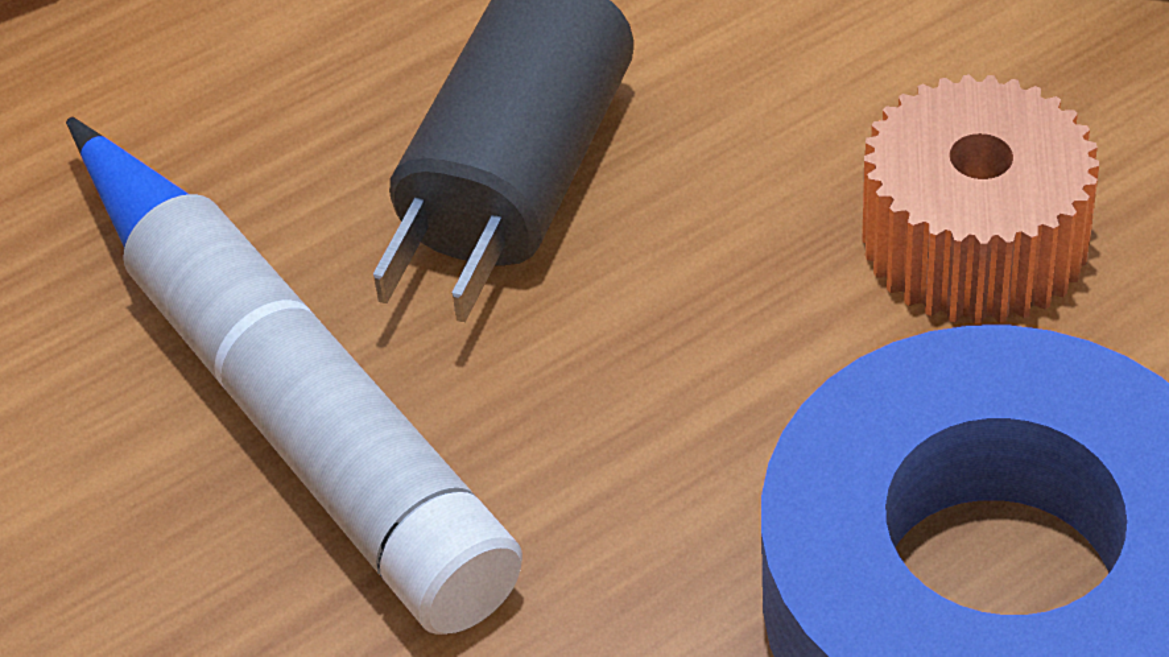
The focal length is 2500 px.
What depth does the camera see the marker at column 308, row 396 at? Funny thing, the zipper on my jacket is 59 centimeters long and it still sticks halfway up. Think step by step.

Physical span ~ 1.6 cm
Endpoints: (238, 402), (324, 326)
Span in pixels = sqrt((324 - 238)**2 + (402 - 326)**2) = 115 px
Distance = focal length * physical span / span in pixels = 2500 * 1.6 / 115 = 34.8 cm
